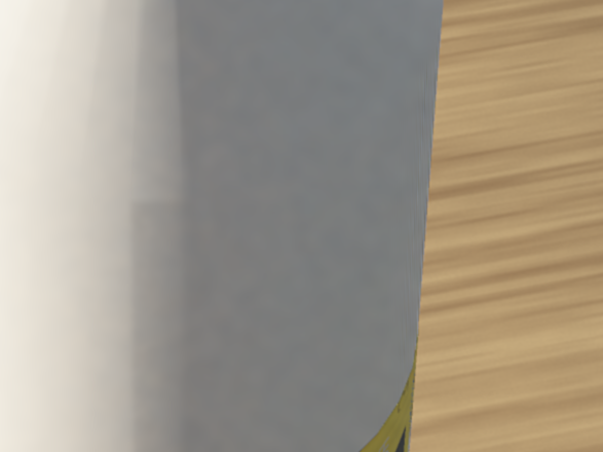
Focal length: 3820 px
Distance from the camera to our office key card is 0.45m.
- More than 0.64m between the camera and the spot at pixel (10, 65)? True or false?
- False.
